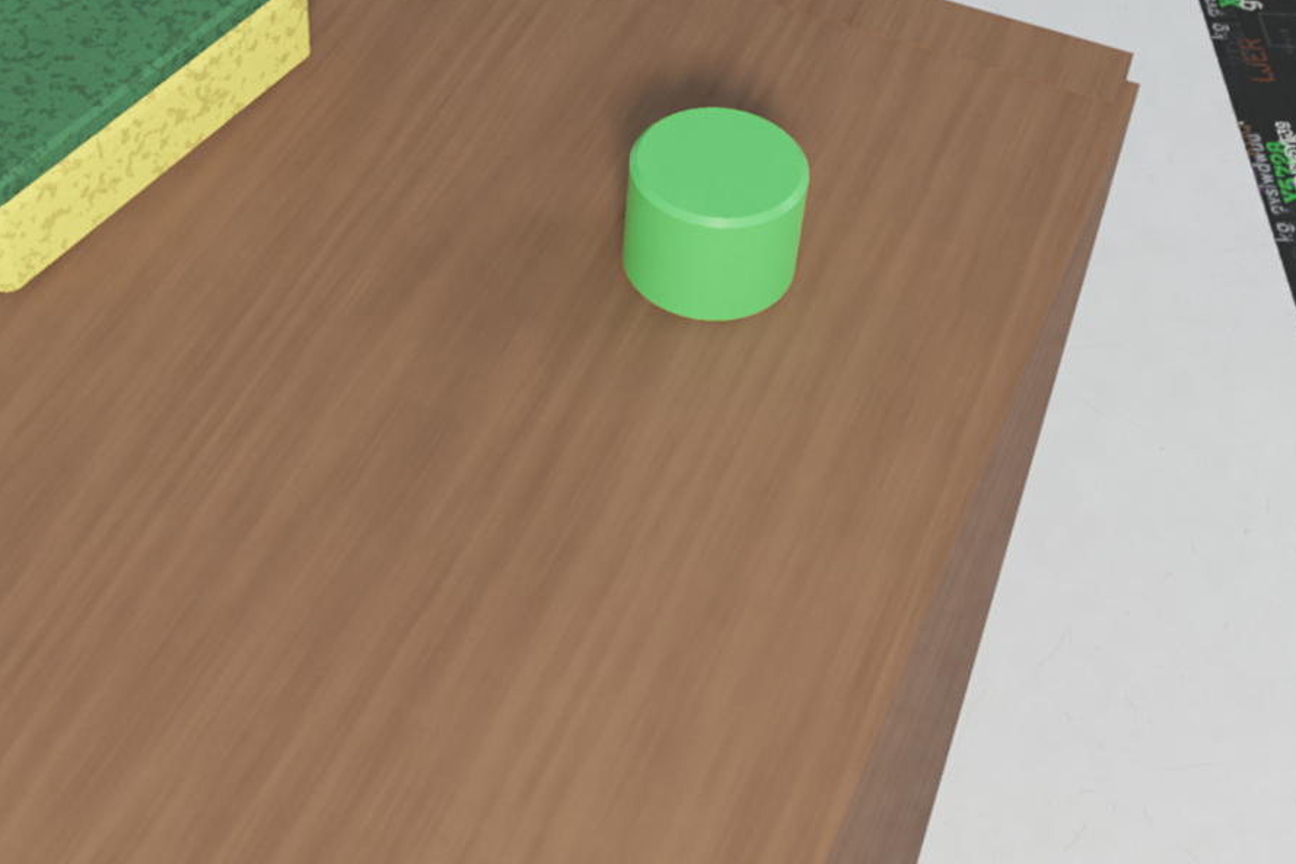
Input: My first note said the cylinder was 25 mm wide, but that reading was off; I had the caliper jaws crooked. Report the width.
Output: Approximately 31 mm.
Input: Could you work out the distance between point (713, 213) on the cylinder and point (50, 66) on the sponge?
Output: About 123 mm.
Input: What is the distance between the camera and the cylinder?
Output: I'd say 389 mm.
